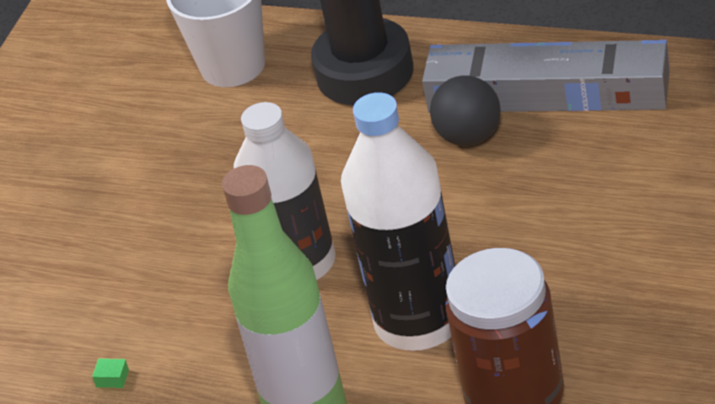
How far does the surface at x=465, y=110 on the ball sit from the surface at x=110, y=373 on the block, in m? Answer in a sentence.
Going straight from the surface at x=110, y=373 on the block to the surface at x=465, y=110 on the ball covers 0.35 m.

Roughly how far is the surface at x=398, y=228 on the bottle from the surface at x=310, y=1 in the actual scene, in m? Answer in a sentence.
The vector from the surface at x=398, y=228 on the bottle to the surface at x=310, y=1 has a length of 1.85 m.

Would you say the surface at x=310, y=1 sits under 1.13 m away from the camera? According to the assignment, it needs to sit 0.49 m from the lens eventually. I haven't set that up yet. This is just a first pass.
No

